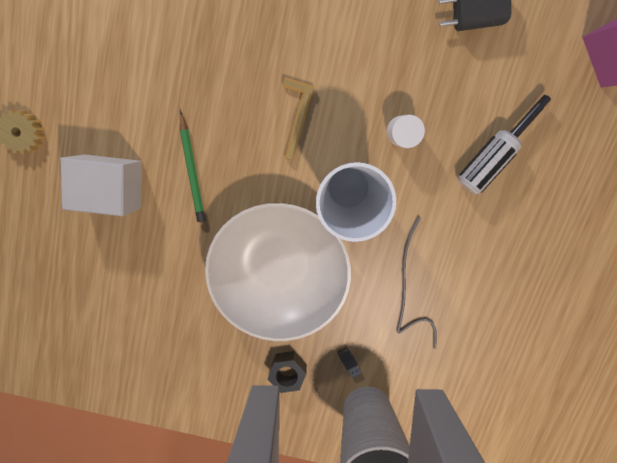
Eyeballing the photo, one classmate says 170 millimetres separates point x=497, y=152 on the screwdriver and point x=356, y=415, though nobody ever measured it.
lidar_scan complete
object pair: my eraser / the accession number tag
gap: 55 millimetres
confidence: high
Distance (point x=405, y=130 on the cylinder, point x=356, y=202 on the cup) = 88 millimetres.
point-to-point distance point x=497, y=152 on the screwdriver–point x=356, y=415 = 302 millimetres.
